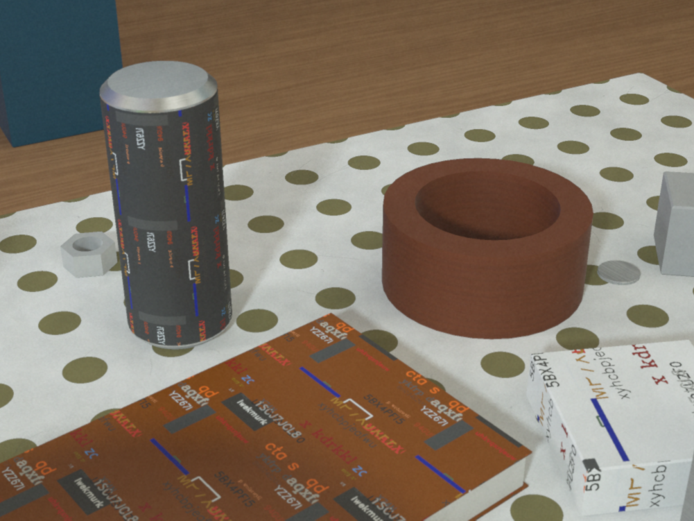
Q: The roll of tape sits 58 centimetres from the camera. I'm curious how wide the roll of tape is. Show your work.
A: Depth ≈ 58.0 cm (from the question)
Edges: (382, 246), (588, 250)
Size in pixels = √((588 - 382)² + (250 - 246)²) = 206 px
Focal length ≈ 1120 px
Real size = depth × size in pixels / focal length = 58.0 × 206 / 1120 = 10.7 cm
